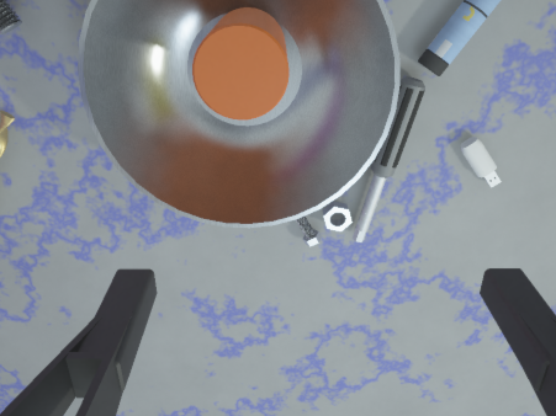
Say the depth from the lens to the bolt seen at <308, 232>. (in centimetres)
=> about 37 centimeters
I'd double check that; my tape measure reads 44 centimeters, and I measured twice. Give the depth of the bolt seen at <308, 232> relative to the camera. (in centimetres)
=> 44 centimeters
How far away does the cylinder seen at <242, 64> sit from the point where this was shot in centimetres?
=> about 28 centimeters
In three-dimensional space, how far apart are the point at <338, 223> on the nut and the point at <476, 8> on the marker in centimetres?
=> about 21 centimeters
